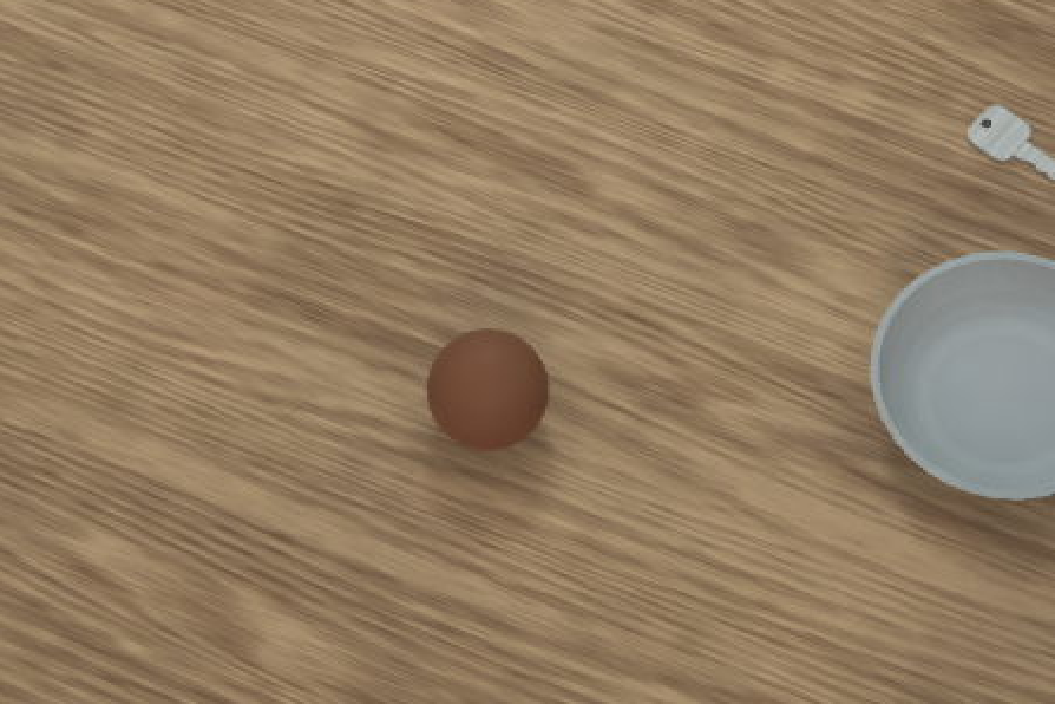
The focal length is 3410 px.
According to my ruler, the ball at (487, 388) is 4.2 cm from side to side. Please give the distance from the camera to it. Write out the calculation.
Real size ≈ 4.2 cm (your figure)
Endpoints: (428, 389), (548, 389)
Size in pixels = 548 - 428 = 120 px
Distance from the camera = focal length * real size / size in pixels = 3410 * 4.2 / 120 = 119.3 cm
